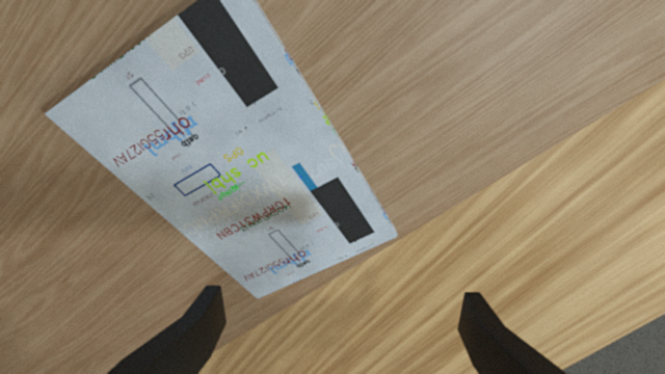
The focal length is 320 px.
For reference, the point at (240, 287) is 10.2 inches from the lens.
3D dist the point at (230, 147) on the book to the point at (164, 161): 1.5 inches.
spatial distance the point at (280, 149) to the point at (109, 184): 4.4 inches.
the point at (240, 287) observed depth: 10.2 inches.
